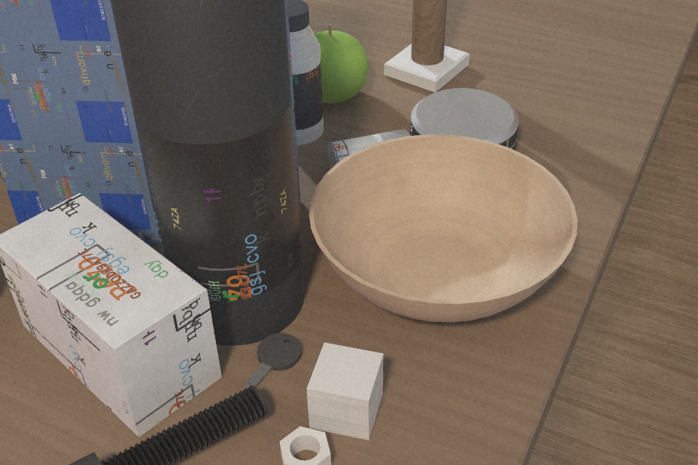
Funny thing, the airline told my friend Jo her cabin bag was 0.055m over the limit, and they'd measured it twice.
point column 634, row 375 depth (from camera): 1.677m
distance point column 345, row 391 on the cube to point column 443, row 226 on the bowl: 0.191m
